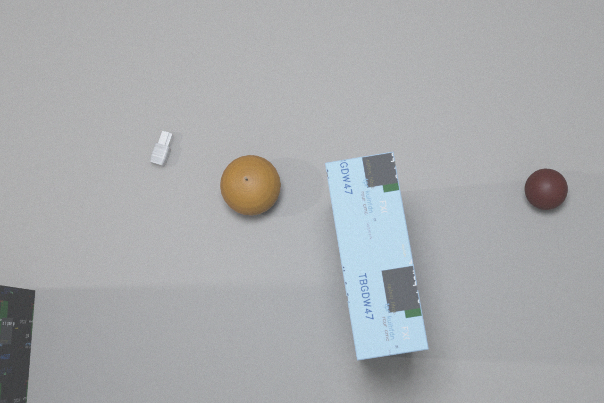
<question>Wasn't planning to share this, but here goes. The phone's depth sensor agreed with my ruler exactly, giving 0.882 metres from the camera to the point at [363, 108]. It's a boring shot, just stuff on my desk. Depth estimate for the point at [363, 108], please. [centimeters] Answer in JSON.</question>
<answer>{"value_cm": 88.2}</answer>
